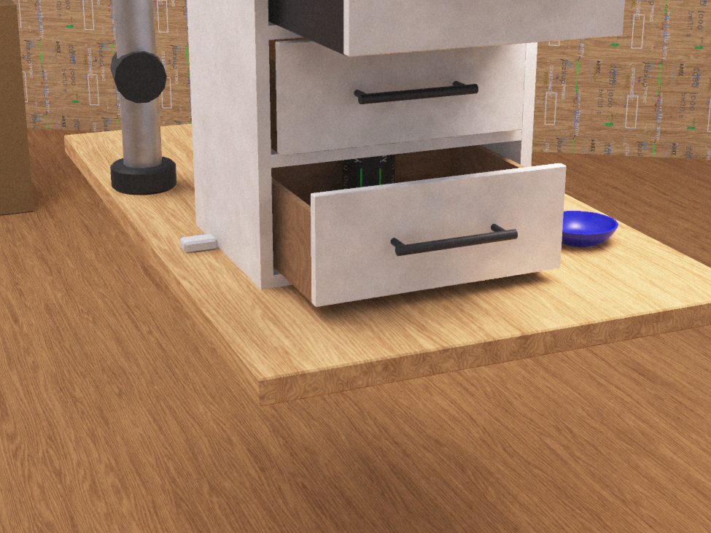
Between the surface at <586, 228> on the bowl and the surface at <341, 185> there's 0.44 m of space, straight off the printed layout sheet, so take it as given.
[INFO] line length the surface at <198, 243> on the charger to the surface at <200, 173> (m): 0.14
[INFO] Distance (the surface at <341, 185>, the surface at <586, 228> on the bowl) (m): 0.44
